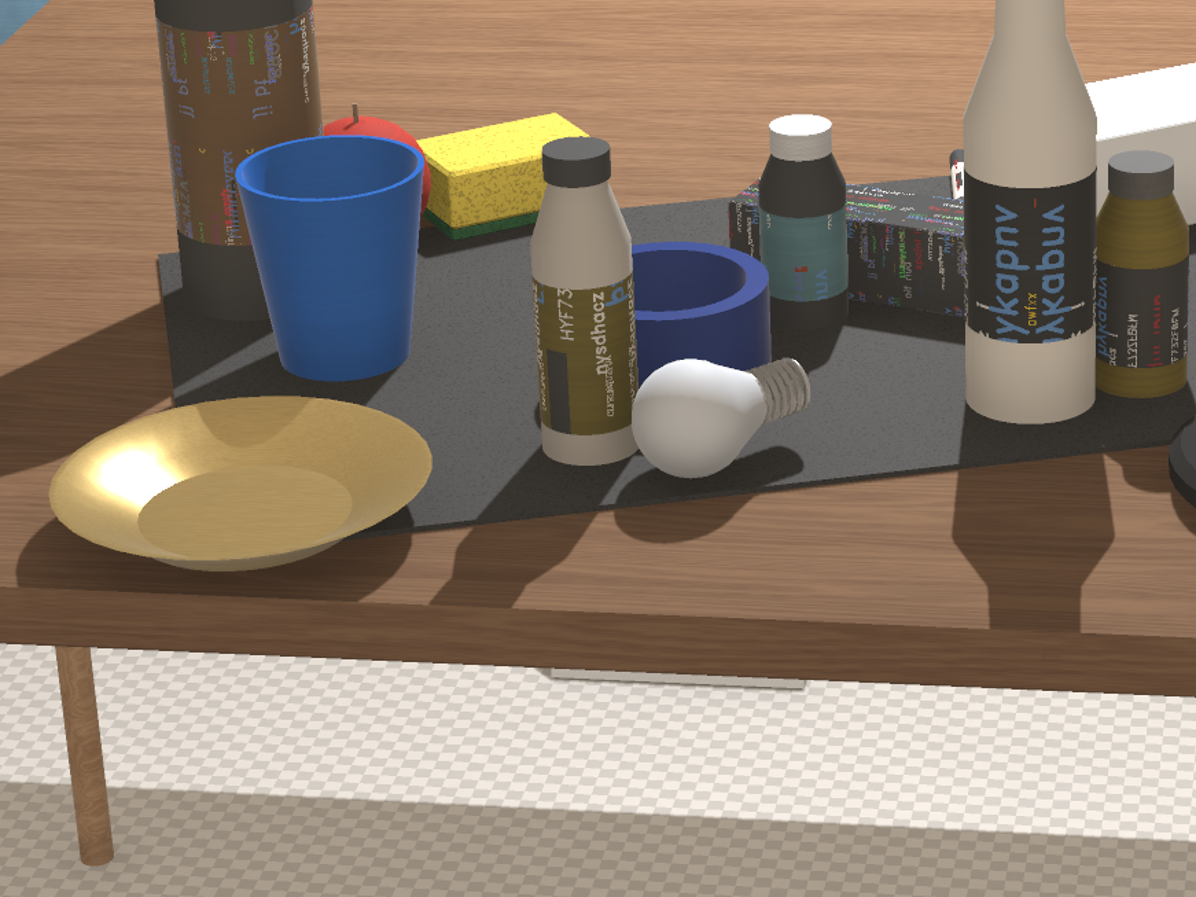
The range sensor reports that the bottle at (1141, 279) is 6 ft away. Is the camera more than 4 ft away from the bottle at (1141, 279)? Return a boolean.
True
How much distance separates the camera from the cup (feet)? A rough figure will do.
6 ft
